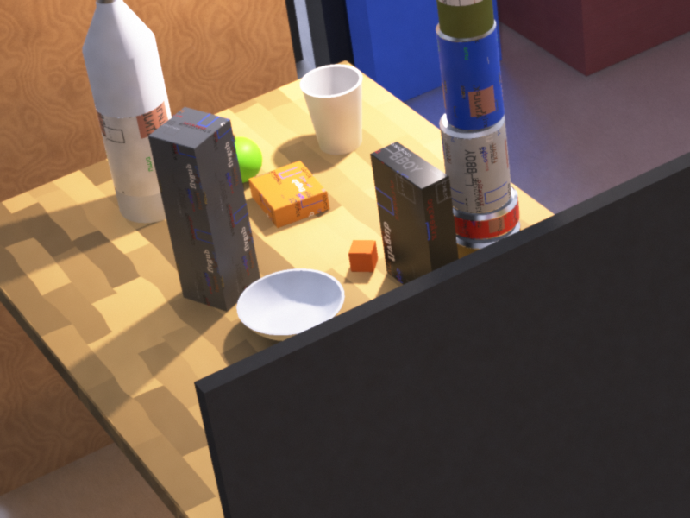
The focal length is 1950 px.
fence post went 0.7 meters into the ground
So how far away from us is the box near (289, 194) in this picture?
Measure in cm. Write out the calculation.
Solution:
Real span ≈ 8.1 cm
Endpoints: (258, 205), (319, 183)
Span in pixels = sqrt((319 - 258)^2 + (205 - 183)^2) = 65 px
Depth = focal length * real span / span in pixels = 1950 * 8.1 / 65 = 243.0 cm
